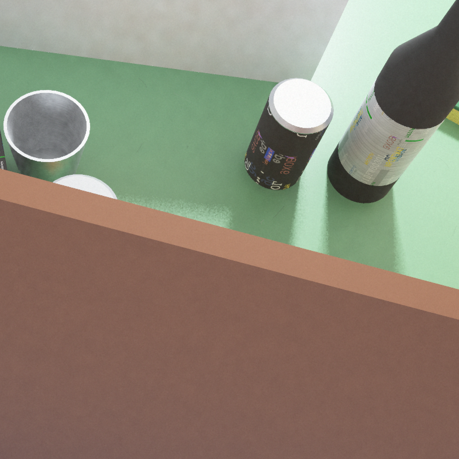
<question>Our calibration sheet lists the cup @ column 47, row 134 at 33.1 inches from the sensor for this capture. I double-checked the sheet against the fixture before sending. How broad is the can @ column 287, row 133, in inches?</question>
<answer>2.5 inches wide.</answer>
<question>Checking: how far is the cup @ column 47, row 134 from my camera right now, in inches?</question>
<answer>The depth is 33.1 inches.</answer>
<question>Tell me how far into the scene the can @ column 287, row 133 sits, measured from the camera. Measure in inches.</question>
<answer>The depth is 30.6 inches.</answer>
